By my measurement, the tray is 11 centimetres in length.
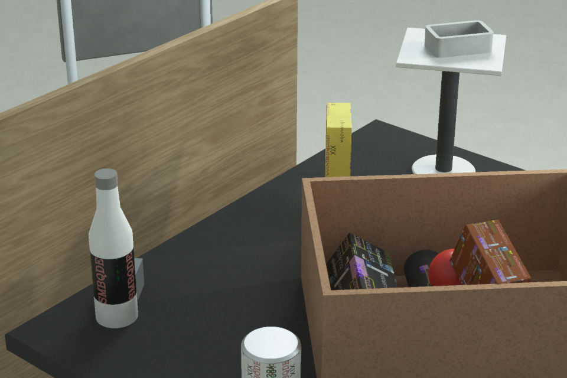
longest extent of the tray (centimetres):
11
